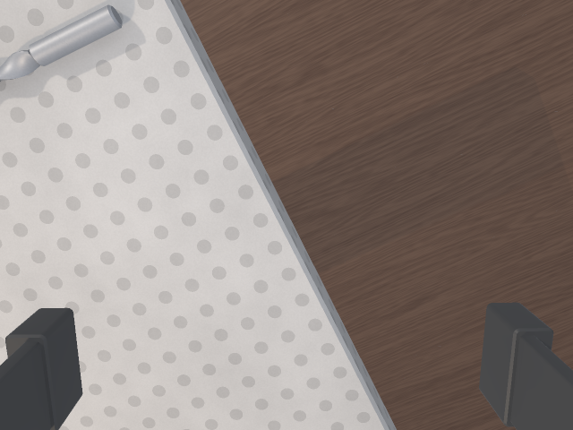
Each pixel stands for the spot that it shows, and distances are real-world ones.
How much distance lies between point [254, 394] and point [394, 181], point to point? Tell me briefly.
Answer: Looks like 73.6 cm.
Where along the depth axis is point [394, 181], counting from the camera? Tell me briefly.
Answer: 94 cm, roughly.
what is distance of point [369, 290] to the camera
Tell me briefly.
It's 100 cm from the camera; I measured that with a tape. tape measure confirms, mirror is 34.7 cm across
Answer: According to the information above, 100 cm.
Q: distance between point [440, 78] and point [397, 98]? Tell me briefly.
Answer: I get 8.4 cm.
